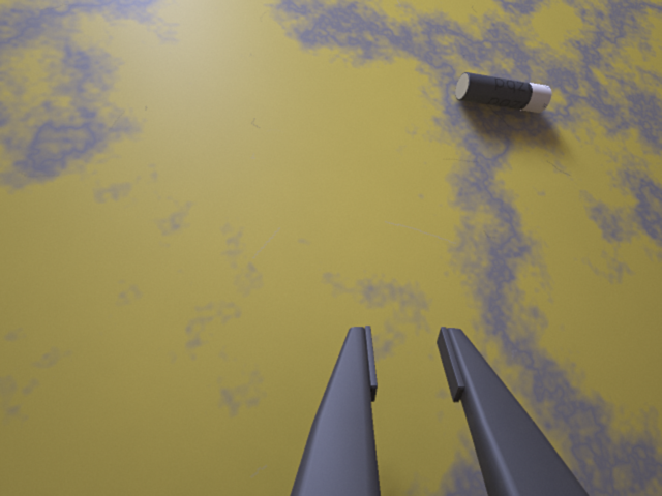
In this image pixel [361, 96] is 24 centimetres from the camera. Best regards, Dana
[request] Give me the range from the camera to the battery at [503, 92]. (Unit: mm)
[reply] 246 millimeters.
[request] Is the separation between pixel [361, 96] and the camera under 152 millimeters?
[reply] No.
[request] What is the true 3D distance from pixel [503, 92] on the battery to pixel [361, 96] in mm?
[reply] 91 millimeters.
